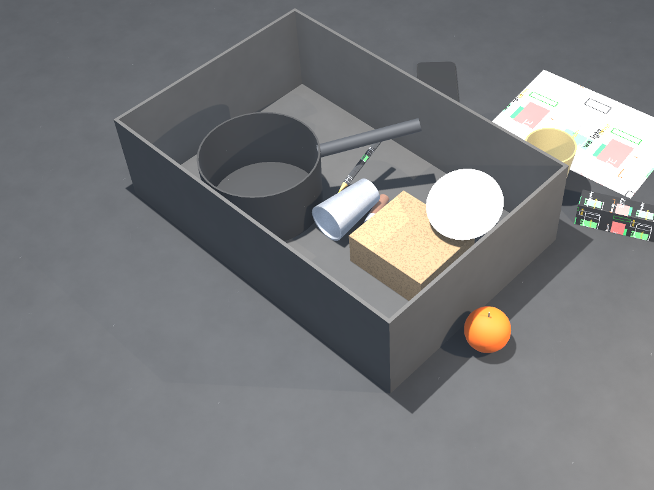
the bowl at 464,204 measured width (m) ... 0.12
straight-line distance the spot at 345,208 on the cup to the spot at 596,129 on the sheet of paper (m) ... 0.52
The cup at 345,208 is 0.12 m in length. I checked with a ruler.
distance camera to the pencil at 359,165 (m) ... 1.7
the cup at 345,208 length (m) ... 0.12
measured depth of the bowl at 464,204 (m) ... 1.62
